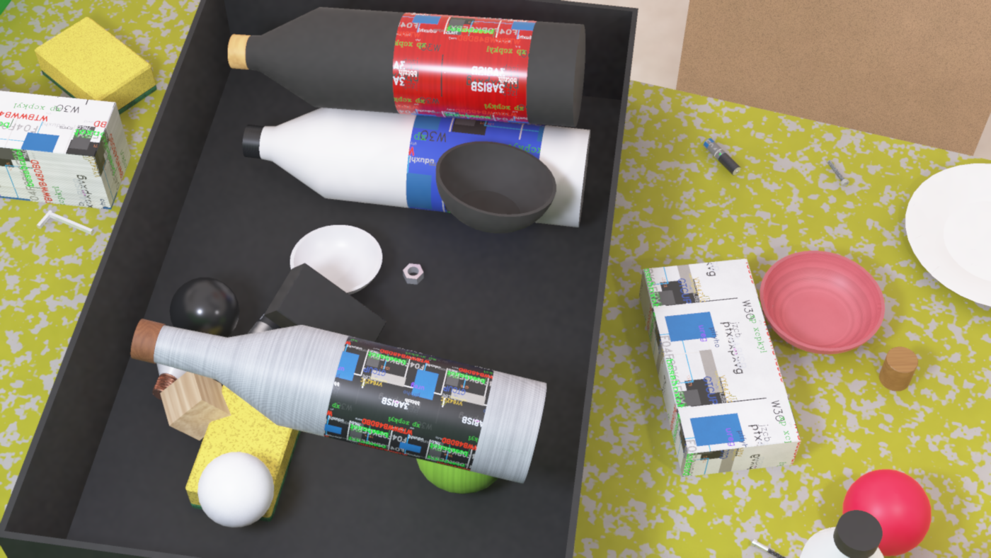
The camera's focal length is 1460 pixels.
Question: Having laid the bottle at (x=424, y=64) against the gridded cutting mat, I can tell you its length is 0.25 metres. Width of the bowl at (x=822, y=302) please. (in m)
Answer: 0.08 metres

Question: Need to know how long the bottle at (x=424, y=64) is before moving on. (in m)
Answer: 0.25 metres

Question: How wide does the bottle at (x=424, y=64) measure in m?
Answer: 0.07 metres

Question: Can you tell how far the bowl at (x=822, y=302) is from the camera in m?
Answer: 1.02 metres

